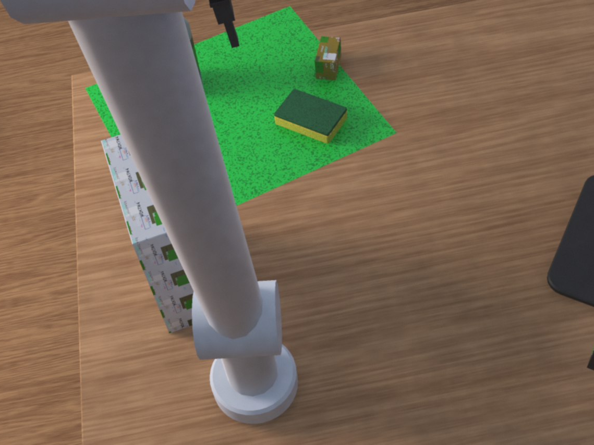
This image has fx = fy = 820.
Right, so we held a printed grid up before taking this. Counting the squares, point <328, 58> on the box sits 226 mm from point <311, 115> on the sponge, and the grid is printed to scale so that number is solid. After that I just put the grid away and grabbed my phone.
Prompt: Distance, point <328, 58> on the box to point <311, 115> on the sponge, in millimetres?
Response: 226 mm

